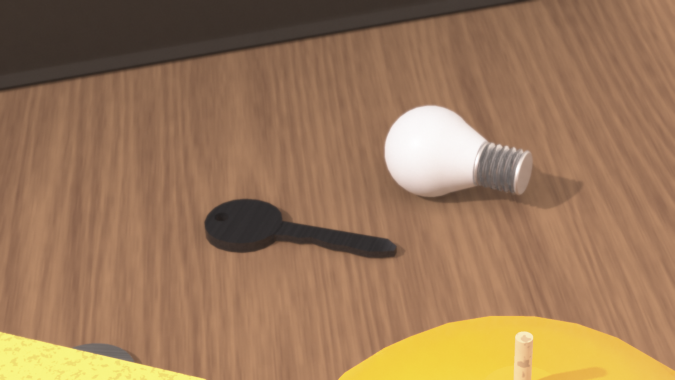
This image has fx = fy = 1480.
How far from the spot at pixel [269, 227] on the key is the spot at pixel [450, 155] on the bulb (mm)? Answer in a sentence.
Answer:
The spot at pixel [450, 155] on the bulb and the spot at pixel [269, 227] on the key are 50mm apart.
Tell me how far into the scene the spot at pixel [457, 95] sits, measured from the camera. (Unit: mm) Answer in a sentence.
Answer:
Measured from the camera, the spot at pixel [457, 95] is 437mm away.
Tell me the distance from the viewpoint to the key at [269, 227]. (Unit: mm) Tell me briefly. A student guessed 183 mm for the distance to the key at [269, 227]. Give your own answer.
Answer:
The key at [269, 227] sits 378mm from the camera.
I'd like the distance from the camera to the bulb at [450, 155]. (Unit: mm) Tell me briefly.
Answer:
The depth of the bulb at [450, 155] is 378mm.
